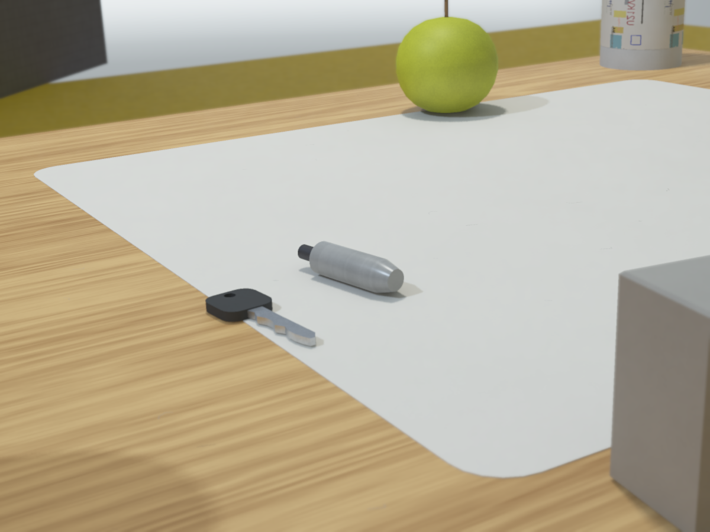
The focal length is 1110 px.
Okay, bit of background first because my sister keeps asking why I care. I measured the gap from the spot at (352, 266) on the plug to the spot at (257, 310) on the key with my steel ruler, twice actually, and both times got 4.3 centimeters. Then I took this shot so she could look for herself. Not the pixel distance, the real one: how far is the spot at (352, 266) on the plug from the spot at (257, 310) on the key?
4.3 centimeters.

